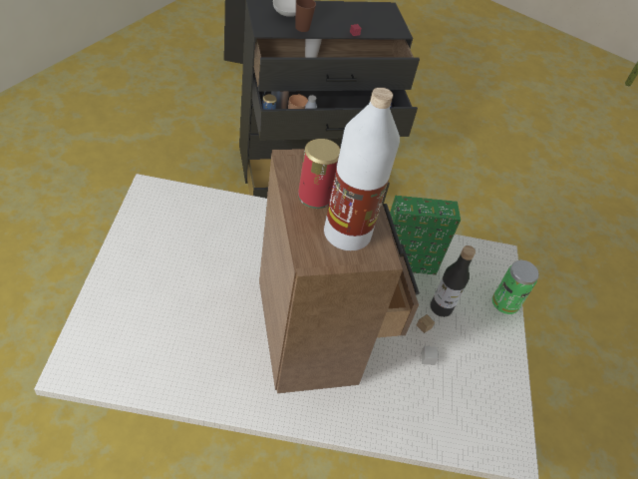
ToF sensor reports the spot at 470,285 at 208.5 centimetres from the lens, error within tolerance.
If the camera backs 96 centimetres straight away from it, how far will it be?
304.5 centimetres
